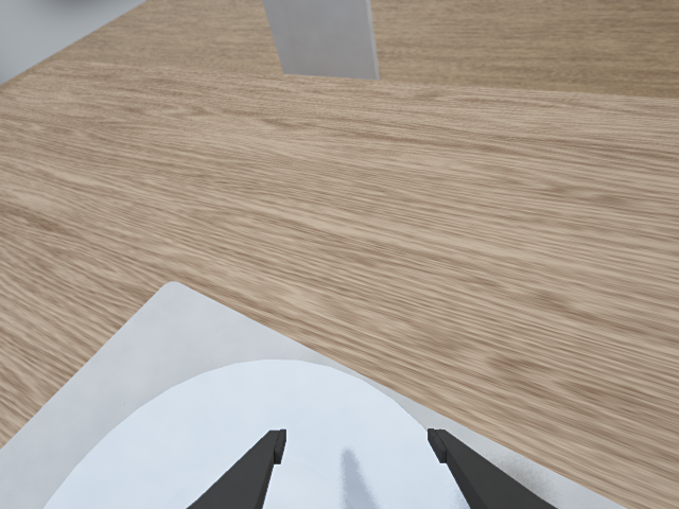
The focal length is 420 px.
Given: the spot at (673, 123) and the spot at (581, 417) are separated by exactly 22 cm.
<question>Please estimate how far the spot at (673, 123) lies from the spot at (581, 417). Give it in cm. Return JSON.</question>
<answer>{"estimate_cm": 22}</answer>
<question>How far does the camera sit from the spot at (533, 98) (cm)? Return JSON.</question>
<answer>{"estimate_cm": 32.2}</answer>
